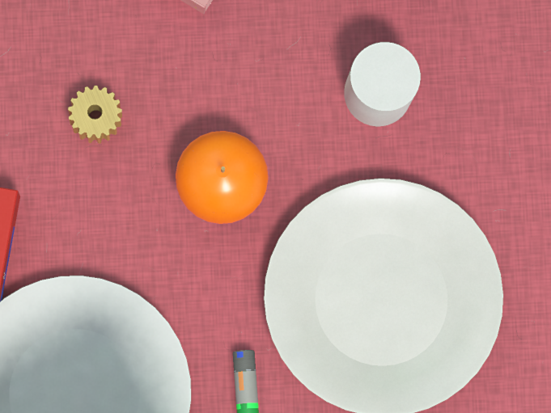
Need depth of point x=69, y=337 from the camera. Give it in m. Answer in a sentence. The camera is 1.59 m from point x=69, y=337.
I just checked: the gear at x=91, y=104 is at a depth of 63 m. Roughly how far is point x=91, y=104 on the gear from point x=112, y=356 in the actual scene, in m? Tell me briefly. Close to 0.16 m.
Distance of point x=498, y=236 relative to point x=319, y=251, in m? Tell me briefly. Close to 0.12 m.
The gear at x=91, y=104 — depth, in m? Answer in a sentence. I think there's been a mix-up: it looks like 1.59 m, not 63 m.
